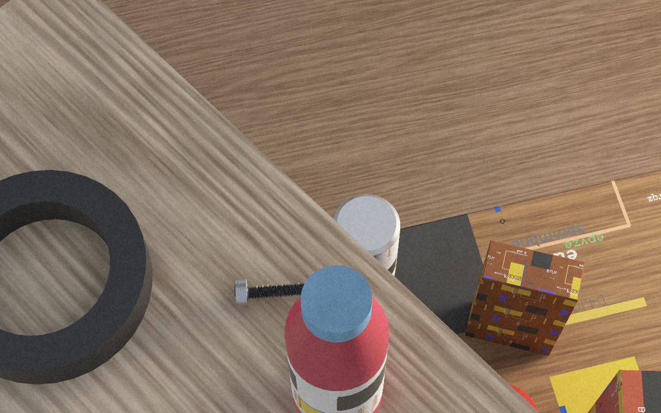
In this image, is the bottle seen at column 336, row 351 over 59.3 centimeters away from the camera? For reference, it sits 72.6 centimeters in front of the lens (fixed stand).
yes
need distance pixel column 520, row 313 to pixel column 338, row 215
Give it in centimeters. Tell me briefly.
Pixel column 520, row 313 and pixel column 338, row 215 are 27.9 centimeters apart.
